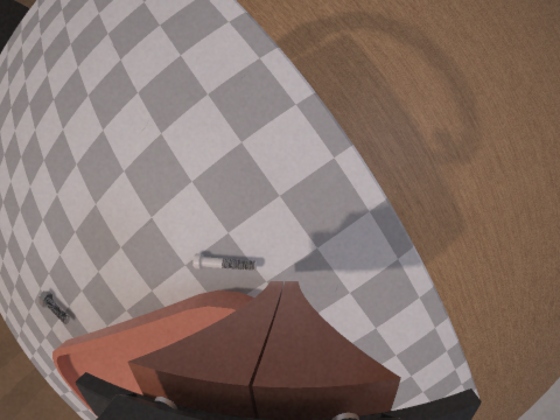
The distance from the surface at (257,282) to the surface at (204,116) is 10.5 cm.
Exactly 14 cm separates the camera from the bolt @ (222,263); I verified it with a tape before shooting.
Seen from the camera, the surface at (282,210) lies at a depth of 14.1 cm.
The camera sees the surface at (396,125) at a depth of 98 cm.
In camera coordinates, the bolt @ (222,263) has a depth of 14 cm.
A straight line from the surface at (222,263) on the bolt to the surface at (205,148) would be 6.8 cm long.
